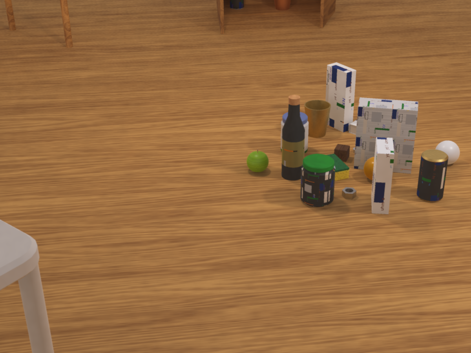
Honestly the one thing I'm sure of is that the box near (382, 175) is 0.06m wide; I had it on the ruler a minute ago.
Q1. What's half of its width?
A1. 0.03m.

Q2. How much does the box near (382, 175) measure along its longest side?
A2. 0.25m.

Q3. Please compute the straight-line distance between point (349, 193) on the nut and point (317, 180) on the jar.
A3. 0.16m.

